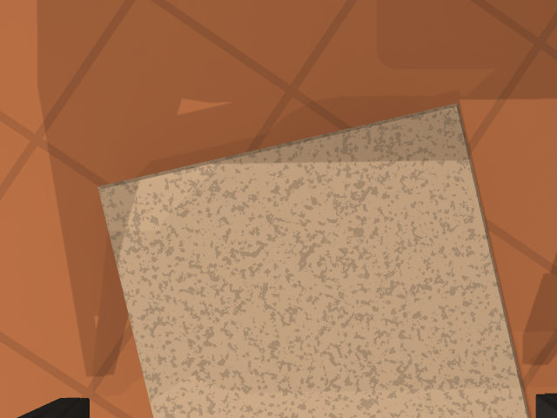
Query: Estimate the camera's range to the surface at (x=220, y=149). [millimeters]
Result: approximately 137 millimeters
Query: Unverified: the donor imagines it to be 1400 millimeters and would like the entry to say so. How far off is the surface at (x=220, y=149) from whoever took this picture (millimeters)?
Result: approximately 137 millimeters
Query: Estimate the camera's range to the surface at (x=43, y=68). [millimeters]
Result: approximately 136 millimeters
